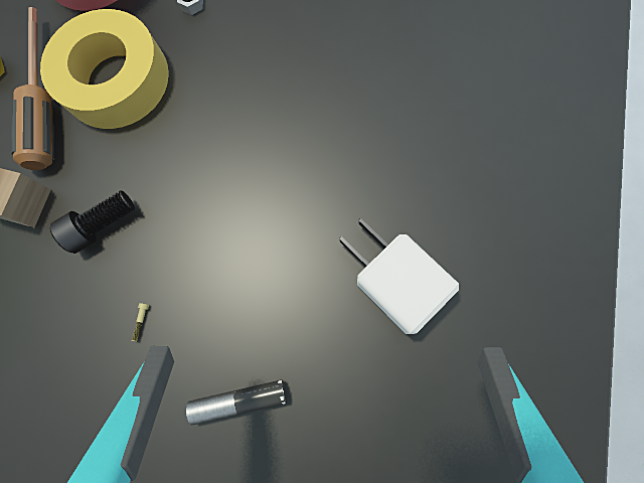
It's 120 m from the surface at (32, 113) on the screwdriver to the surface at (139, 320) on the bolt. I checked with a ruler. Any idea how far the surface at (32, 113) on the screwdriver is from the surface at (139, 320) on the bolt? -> About 124 mm, going by the photo. Is 120 m a typo?
